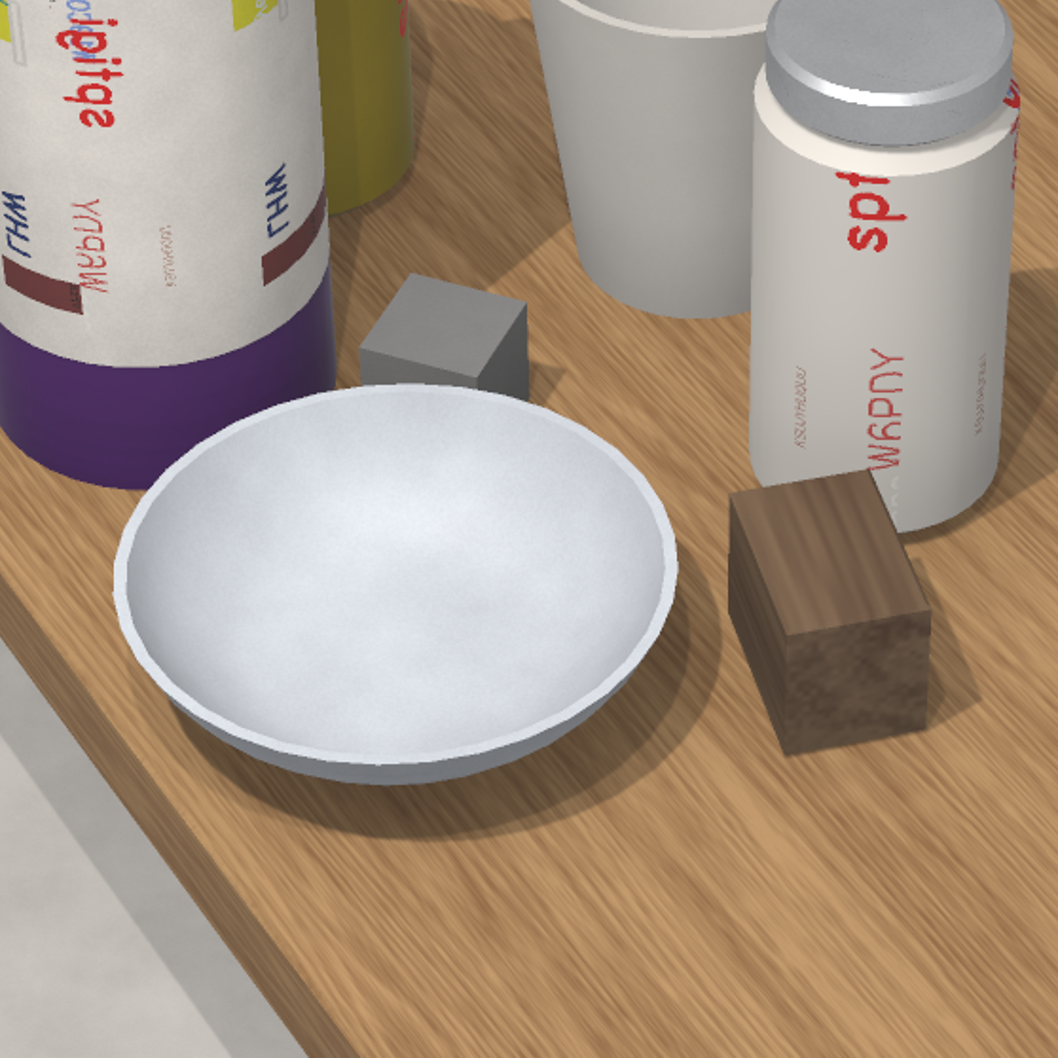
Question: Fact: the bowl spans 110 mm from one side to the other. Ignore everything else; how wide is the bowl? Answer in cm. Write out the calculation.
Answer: Physical span ~ 11.0 cm, as given
No estimate is needed, so the answer is 11.0 cm.
